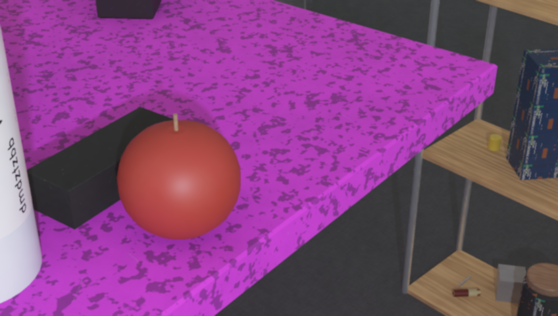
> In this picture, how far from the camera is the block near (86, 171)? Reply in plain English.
About 524 millimeters.
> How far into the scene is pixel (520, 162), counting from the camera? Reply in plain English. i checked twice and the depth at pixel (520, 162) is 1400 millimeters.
The stated value is 1400 millimeters.
